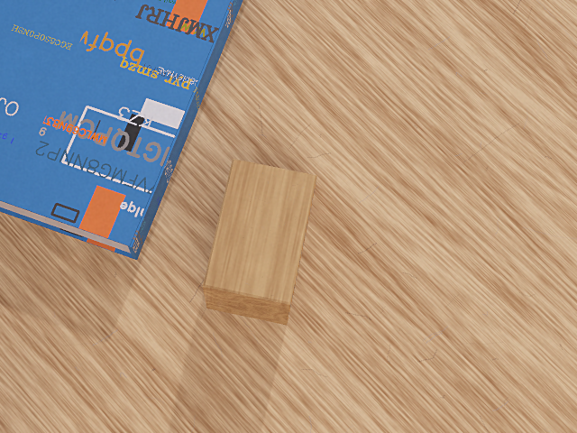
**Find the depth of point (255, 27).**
Its depth is about 0.534 m.

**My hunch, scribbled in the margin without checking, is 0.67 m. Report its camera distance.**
Estimated at 0.534 m.

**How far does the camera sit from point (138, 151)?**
About 0.486 m from the camera.

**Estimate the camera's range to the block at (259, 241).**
Maybe 0.451 m.

